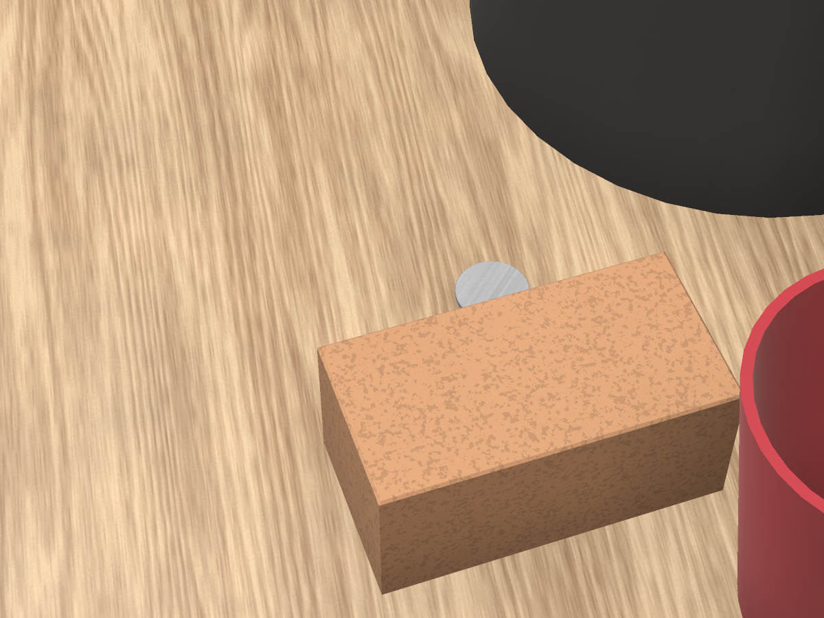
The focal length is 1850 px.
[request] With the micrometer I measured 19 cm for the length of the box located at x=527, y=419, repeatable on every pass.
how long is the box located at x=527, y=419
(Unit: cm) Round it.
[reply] 19 cm.
